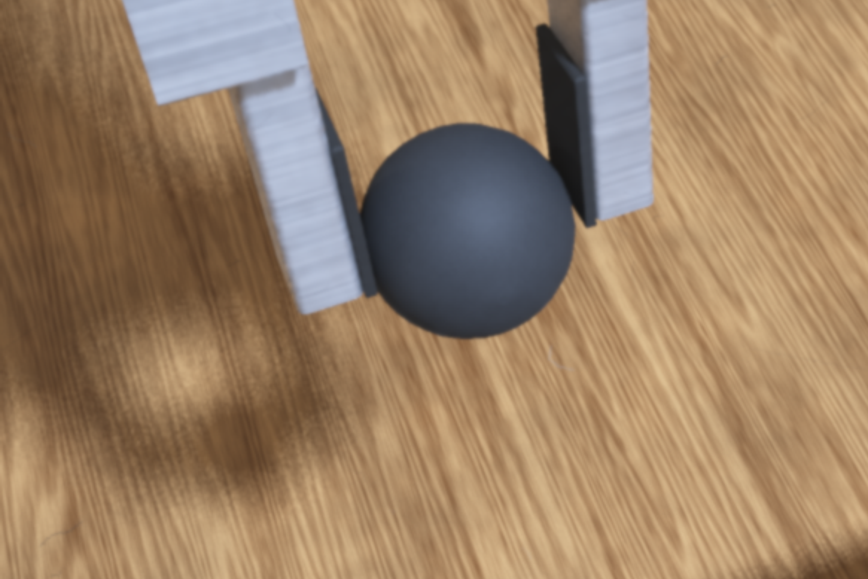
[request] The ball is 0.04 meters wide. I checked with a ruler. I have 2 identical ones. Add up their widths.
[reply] 0.08 meters
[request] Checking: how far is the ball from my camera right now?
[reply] 0.258 meters
